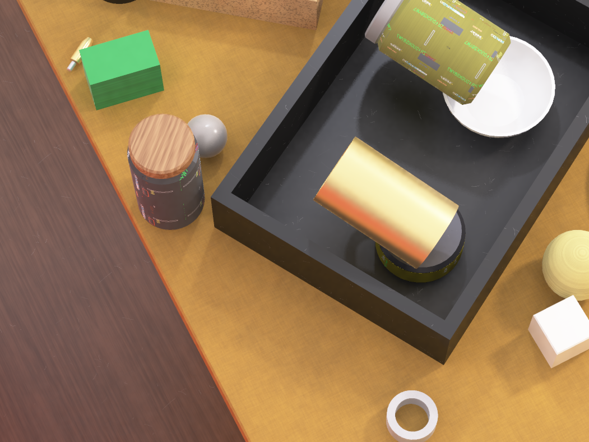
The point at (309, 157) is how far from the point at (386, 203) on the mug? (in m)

0.18 meters

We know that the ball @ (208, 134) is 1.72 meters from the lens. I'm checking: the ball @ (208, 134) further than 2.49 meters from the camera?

no

